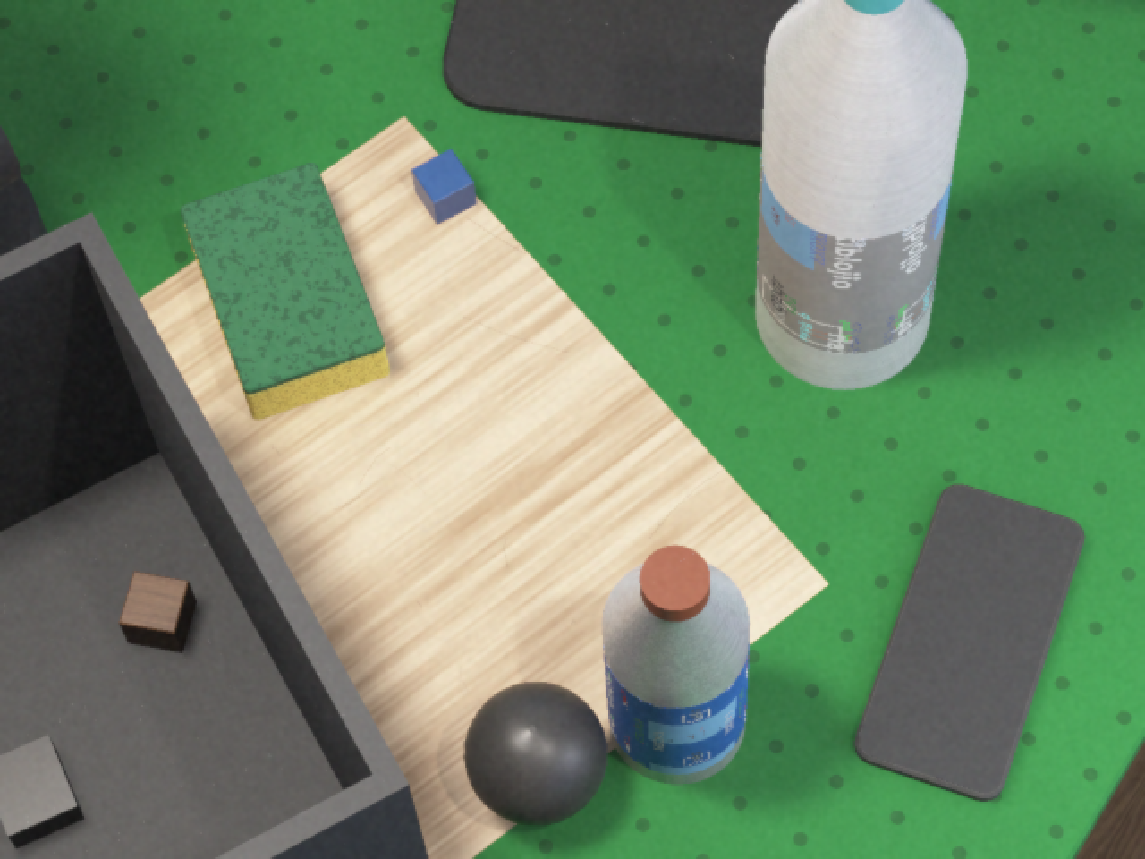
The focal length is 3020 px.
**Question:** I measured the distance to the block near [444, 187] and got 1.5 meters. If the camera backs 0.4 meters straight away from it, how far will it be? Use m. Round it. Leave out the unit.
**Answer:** 1.9

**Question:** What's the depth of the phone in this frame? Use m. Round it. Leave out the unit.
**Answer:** 1.4

